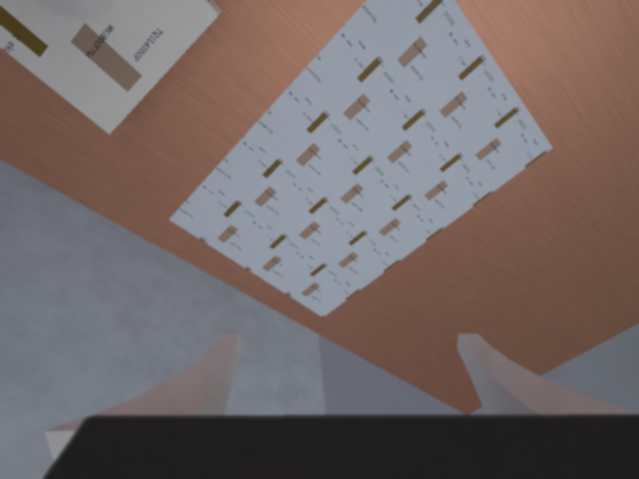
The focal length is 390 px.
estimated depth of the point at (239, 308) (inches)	36.3
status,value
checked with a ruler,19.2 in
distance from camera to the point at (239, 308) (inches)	19.2
